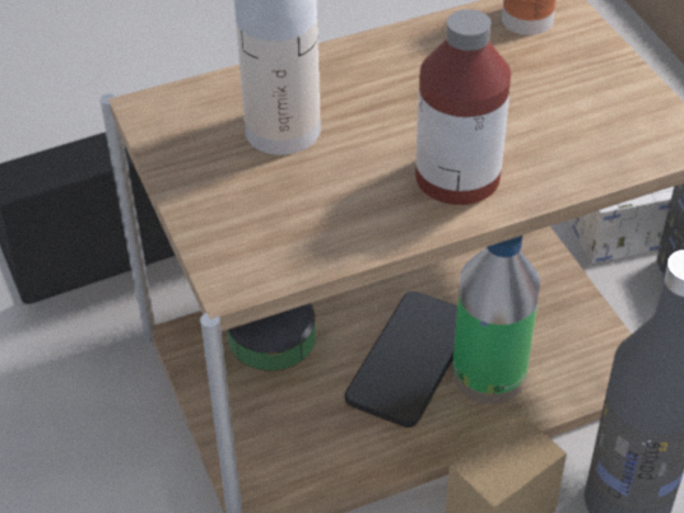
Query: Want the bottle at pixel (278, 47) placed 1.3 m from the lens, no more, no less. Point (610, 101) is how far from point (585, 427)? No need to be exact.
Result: 0.32 m
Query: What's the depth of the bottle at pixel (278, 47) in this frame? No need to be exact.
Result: 0.93 m
